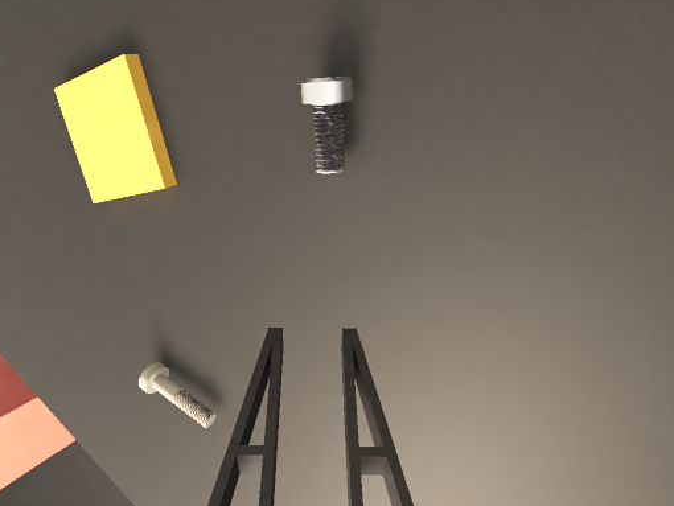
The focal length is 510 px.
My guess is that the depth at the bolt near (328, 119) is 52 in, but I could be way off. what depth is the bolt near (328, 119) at Around 7.4 in.
